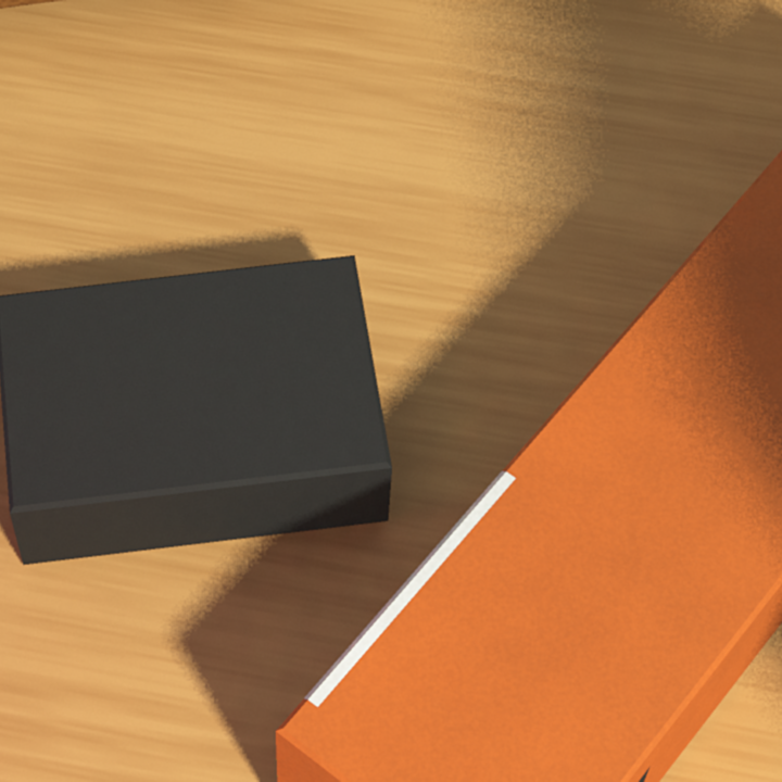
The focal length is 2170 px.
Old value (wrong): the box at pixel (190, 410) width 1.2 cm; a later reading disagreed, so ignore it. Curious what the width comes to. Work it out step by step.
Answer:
Depth: about 36.6 cm
Edges: (3, 431), (377, 388)
Apparent size = sqrt((377 - 3)^2 + (431 - 388)^2) = 376 px
Actual size = depth * apparent size / focal length = 36.6 * 376 / 2170 = 6.3 cm
